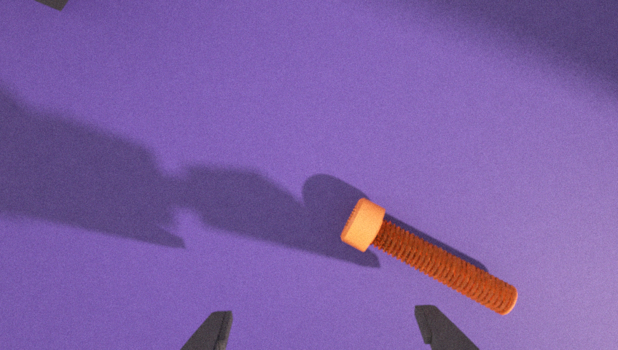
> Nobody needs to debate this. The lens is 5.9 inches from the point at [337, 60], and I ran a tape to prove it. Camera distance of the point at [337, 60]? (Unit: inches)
5.9 inches.
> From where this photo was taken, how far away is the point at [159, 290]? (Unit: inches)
6.8 inches.
